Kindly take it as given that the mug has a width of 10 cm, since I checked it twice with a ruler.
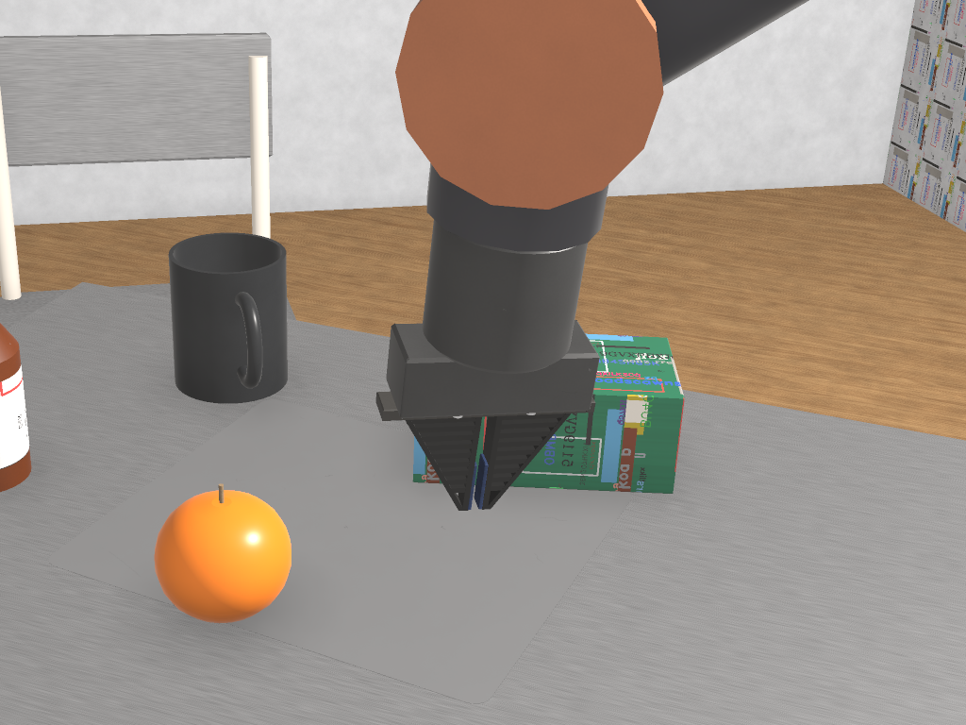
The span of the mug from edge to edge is 10 cm.
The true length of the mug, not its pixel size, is 16 cm.
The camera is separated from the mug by 121 cm.
